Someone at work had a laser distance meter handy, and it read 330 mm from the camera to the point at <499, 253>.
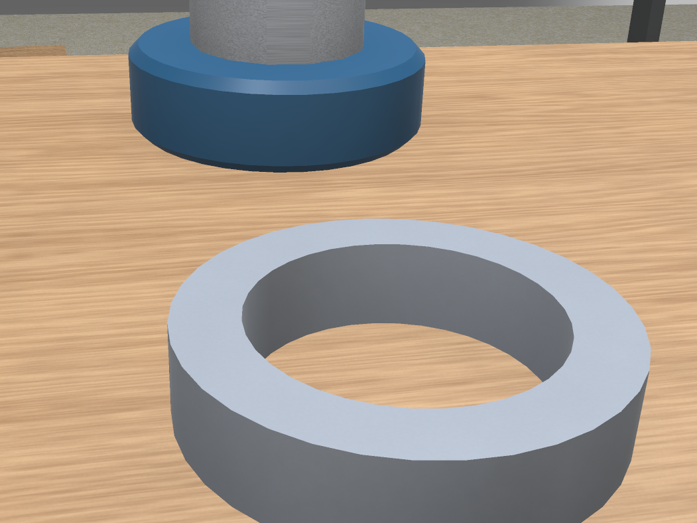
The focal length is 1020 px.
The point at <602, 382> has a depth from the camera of 263 mm.
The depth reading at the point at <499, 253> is 330 mm.
